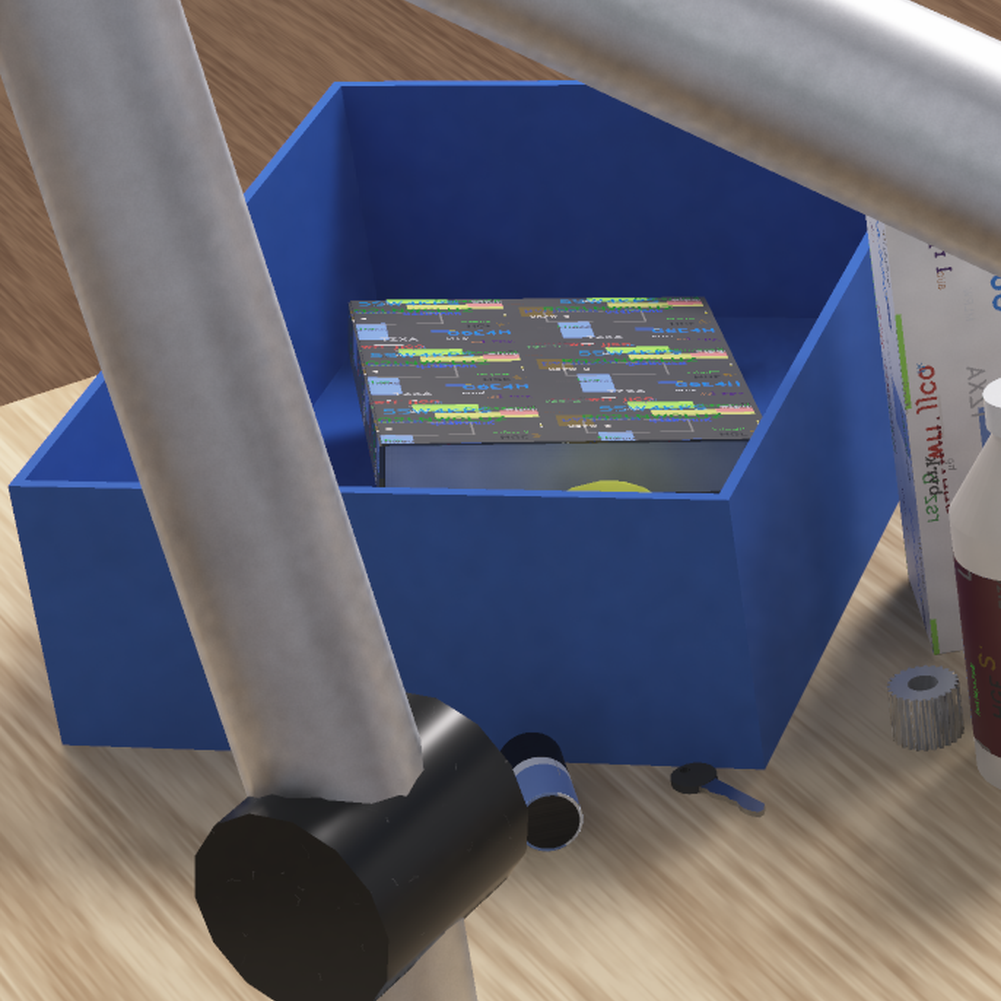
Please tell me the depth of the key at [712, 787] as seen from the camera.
Approximately 2.02 m

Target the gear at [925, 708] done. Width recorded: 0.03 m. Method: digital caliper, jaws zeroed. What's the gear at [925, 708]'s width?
0.03 m

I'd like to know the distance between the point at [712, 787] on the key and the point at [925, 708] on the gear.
Approximately 0.1 m

